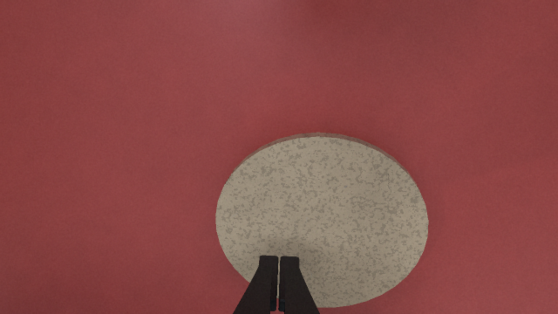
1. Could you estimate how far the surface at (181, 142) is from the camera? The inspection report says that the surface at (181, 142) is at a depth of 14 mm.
That 14 mm doesn't fit this picture. I'd estimate 13.8cm.
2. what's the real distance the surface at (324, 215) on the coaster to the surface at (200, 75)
About 7.1cm.
